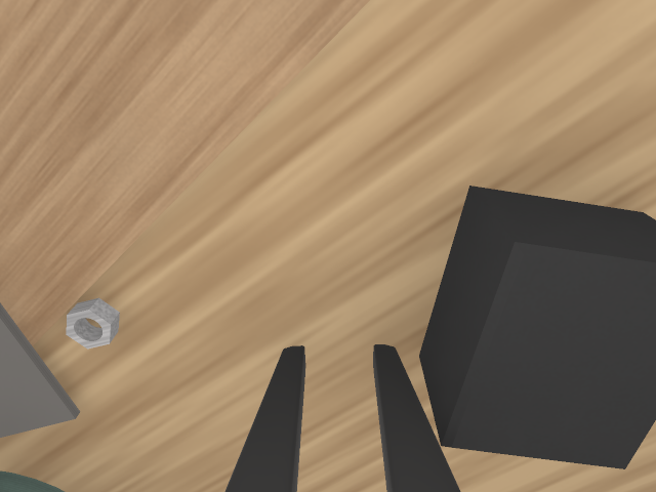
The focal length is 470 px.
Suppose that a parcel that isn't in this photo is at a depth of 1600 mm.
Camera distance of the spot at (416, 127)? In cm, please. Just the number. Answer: 8.9
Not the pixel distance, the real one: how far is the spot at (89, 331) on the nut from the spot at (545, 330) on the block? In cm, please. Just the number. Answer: 9.6
